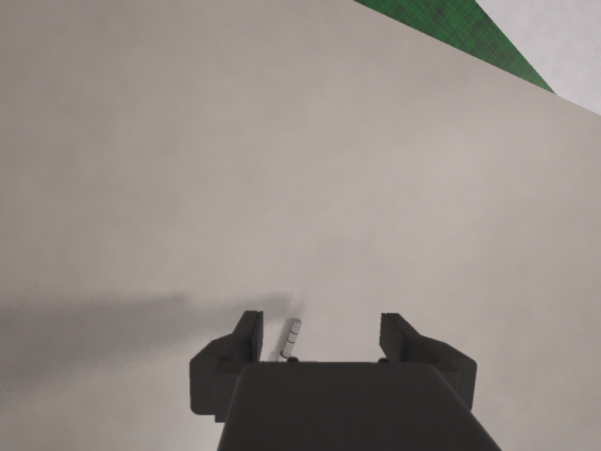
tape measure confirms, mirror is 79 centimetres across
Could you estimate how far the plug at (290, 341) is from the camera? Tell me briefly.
Looks like 20 centimetres.

